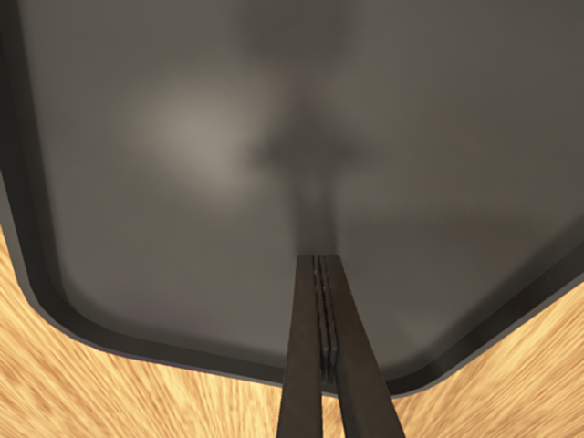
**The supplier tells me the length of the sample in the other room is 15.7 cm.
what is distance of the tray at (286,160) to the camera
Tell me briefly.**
About 9 cm.

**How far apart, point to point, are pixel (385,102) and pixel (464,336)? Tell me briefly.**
Straight line: 13.6 cm.

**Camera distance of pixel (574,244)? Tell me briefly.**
Approximately 10.9 cm.

